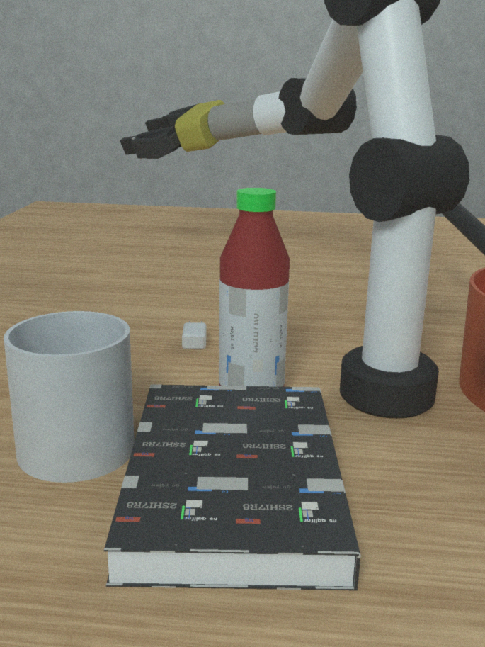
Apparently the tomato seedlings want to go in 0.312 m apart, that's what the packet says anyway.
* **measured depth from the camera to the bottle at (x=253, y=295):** 0.522 m
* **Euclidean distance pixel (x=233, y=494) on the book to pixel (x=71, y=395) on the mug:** 0.121 m
